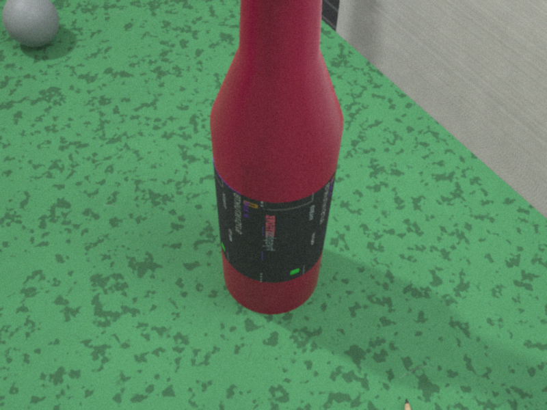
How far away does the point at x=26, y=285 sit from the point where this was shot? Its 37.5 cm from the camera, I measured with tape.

The point at x=26, y=285 sits 37.5 cm from the camera.

